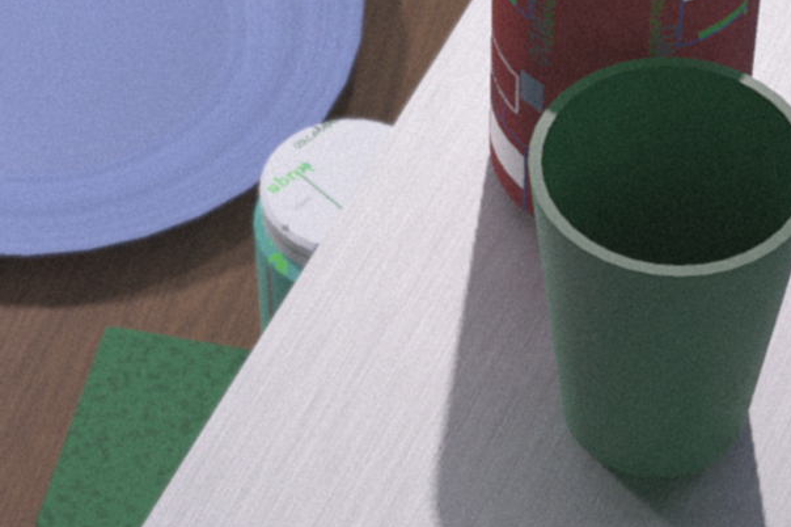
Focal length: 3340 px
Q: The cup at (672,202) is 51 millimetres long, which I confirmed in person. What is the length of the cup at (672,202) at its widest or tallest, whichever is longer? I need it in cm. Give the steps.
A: True span ≈ 5.1 cm (from the question)
There's nothing to calculate: the length is 5.1 cm.
